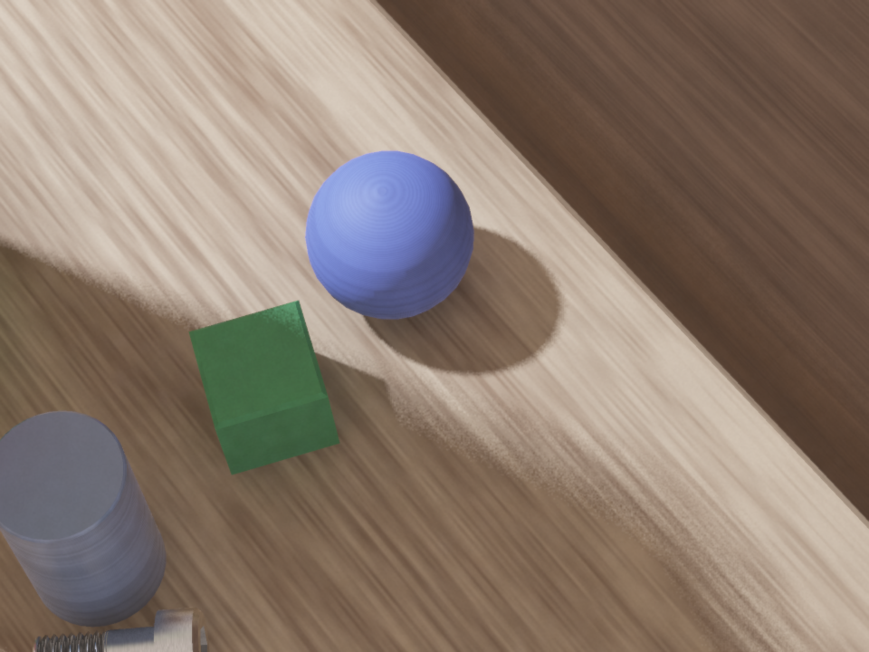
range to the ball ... 0.543 m
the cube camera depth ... 0.539 m
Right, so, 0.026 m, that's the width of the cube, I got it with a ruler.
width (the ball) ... 0.039 m
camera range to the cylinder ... 0.498 m
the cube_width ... 0.026 m
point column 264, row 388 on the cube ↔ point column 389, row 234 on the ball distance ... 0.045 m
